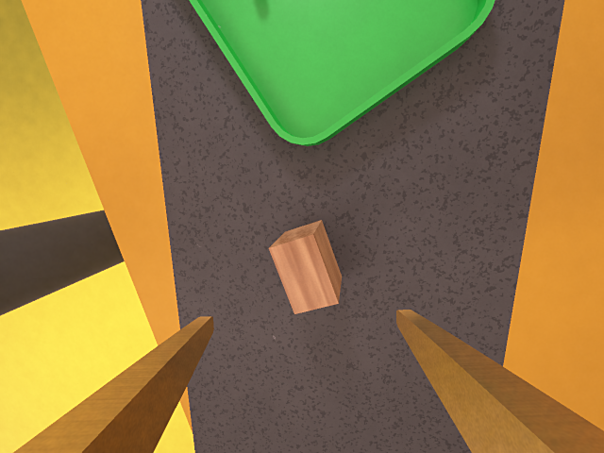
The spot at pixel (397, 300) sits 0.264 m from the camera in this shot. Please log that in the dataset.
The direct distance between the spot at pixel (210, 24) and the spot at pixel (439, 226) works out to 0.243 m.
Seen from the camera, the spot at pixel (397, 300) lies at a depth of 0.264 m.
